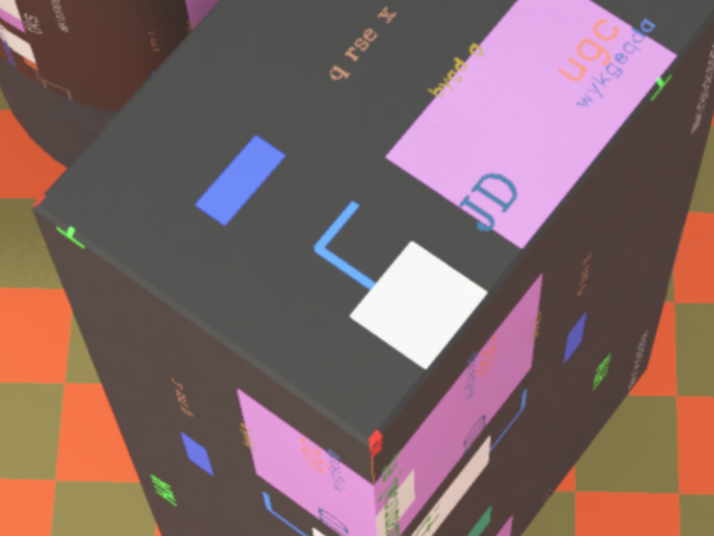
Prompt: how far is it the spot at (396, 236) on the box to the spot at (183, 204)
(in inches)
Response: 1.2 inches

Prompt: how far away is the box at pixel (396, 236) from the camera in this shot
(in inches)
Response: 11.8 inches

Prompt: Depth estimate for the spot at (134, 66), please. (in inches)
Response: 17.1 inches

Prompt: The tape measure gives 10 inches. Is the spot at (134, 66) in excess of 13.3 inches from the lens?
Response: Nope

